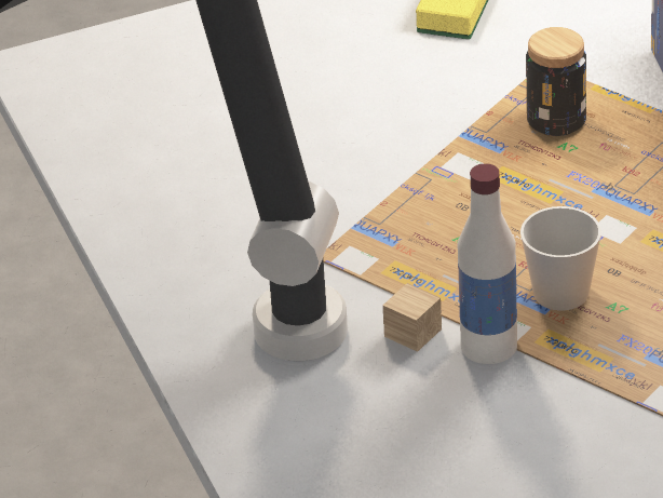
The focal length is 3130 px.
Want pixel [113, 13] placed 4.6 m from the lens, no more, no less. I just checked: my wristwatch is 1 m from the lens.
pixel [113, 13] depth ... 5.5 m.
